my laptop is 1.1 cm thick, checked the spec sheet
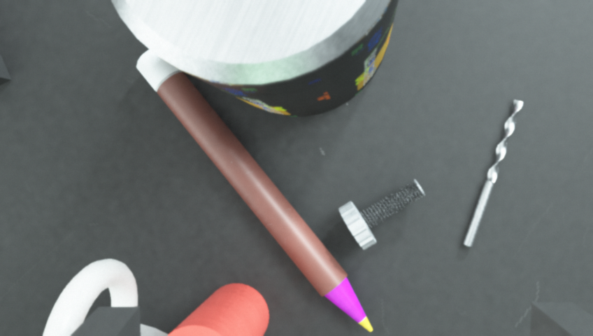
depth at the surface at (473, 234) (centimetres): 22.1
